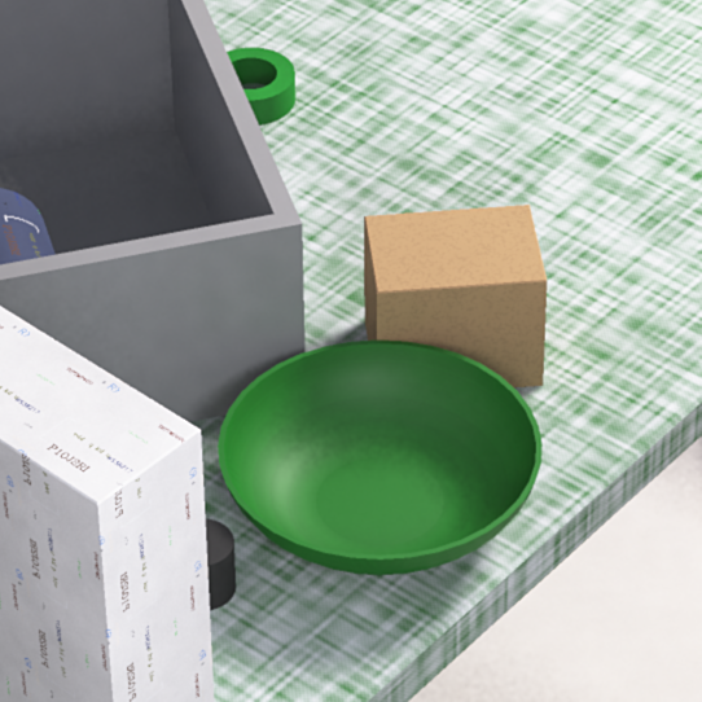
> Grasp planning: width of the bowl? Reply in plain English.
About 0.16 m.
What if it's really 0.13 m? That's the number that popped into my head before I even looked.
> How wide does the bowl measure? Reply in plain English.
The bowl: about 0.16 m.
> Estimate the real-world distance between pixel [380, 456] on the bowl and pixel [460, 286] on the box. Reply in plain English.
approx 0.1 m
